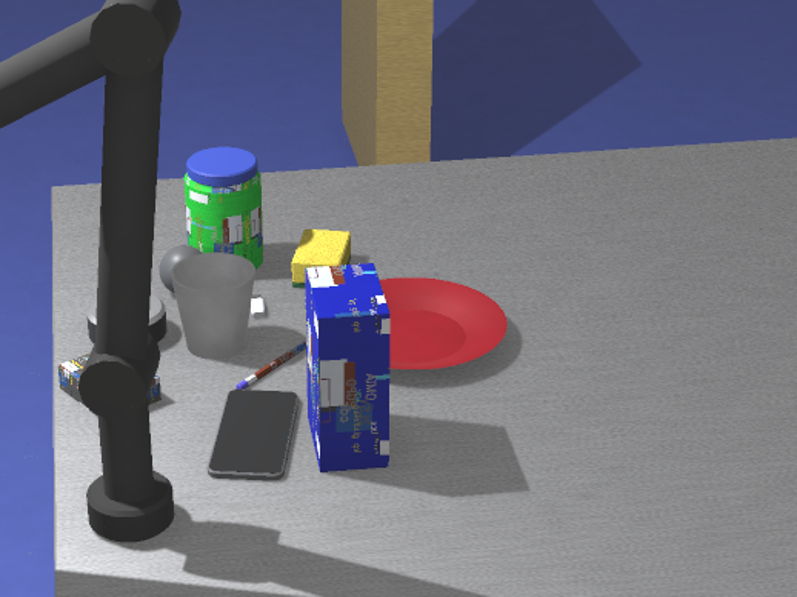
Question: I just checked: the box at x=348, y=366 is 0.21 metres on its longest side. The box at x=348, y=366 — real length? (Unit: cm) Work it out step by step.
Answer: Actual size ≈ 21.0 cm (given)
There's nothing to calculate: the length is 21.0 cm.
